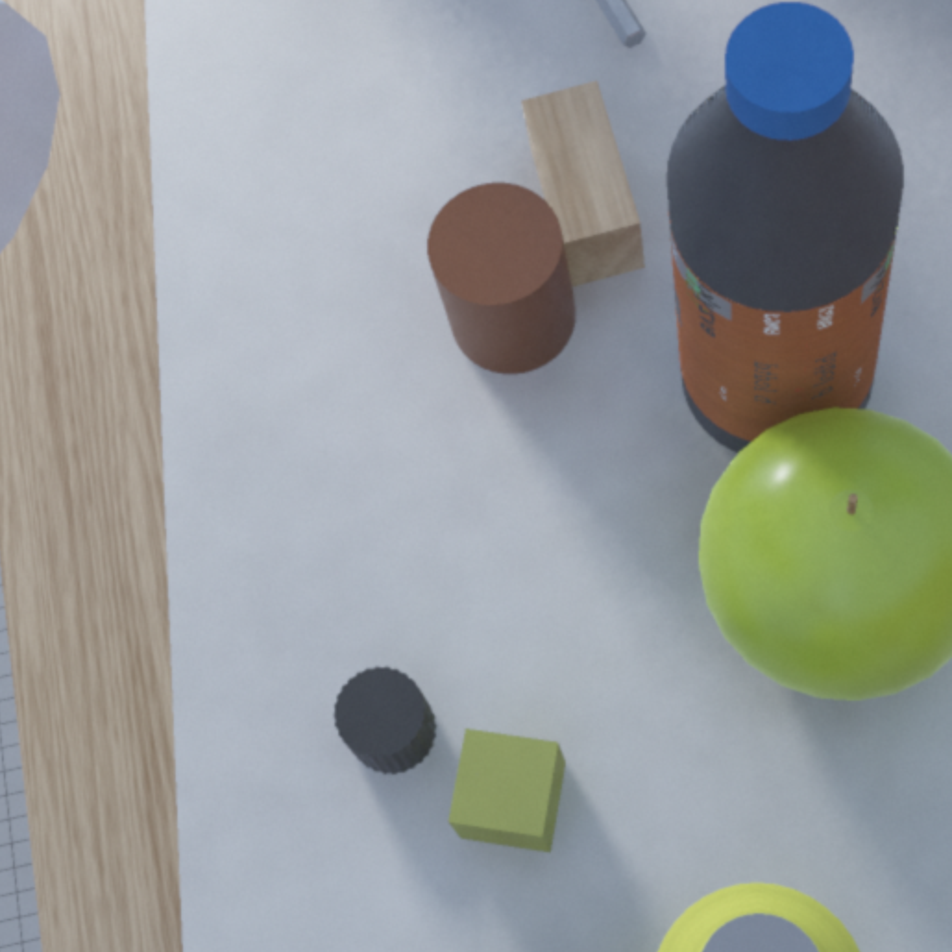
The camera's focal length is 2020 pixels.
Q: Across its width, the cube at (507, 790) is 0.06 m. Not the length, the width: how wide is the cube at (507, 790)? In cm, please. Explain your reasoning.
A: True size ≈ 6.0 cm (from the question)
No estimate is needed, so the answer is 6.0 cm.
